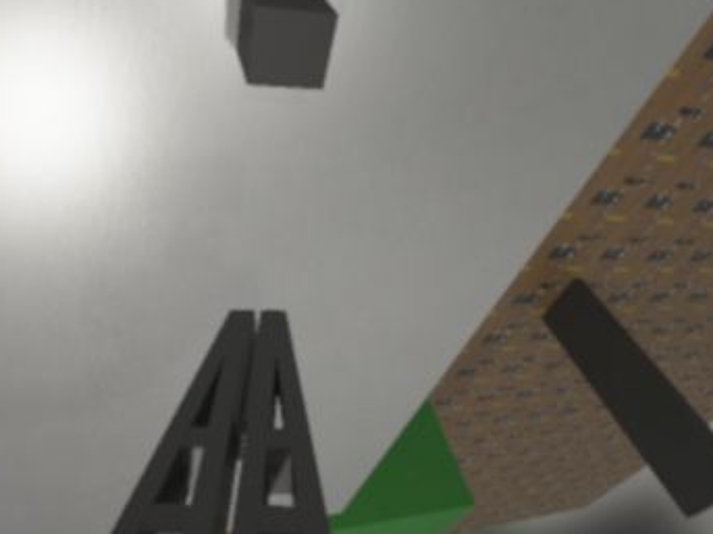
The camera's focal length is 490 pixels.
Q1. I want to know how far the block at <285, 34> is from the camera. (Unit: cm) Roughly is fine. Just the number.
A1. 27

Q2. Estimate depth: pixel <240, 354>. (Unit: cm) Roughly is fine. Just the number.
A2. 8

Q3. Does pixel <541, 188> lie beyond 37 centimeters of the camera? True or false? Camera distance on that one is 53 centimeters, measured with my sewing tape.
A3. True.

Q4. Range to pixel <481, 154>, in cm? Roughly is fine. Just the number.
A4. 47

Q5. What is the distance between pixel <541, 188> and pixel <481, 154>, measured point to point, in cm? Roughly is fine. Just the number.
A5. 10

